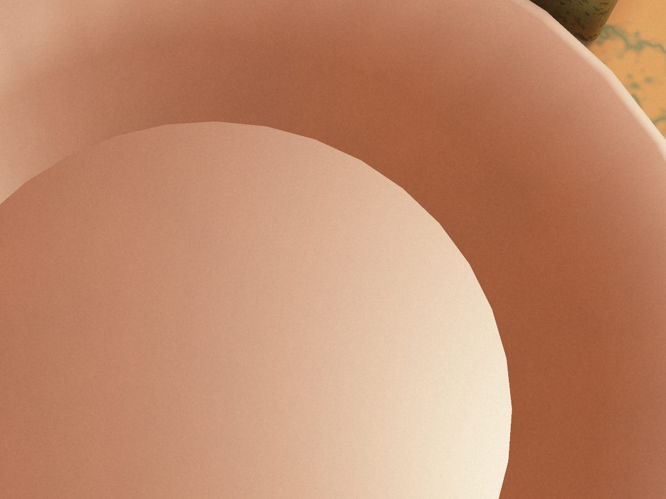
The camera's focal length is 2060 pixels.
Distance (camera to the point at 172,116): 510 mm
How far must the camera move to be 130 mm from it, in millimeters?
380 mm
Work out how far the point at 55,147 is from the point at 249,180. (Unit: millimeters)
roughly 49 mm
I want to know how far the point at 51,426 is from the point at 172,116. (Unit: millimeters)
roughly 83 mm
